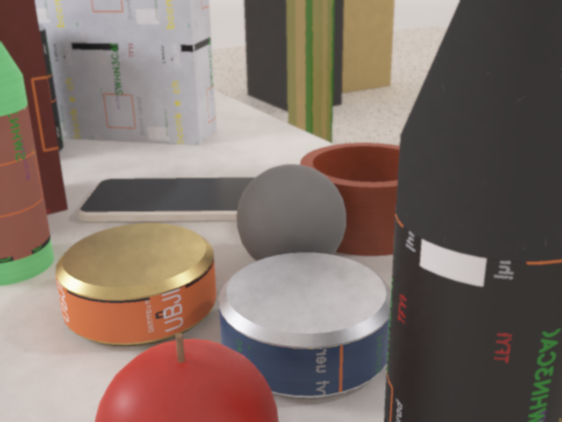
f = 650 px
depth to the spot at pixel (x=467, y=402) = 18.7 cm
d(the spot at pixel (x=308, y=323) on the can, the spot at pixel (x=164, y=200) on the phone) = 23.8 cm
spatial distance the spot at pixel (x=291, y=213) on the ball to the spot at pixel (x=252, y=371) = 14.5 cm
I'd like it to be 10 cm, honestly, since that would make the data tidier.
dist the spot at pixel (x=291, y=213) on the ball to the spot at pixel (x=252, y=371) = 14.5 cm
